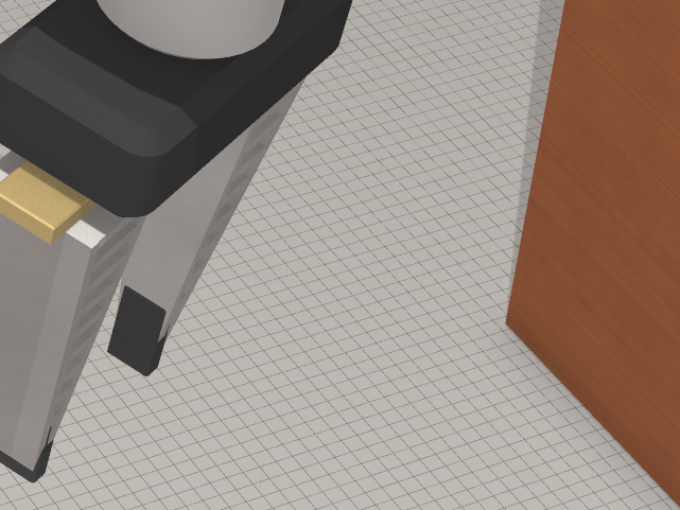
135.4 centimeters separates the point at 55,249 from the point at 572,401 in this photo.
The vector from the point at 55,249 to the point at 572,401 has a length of 135.4 centimeters.
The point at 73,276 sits 65.5 centimeters from the camera.
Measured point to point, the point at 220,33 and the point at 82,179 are 3.7 centimeters apart.
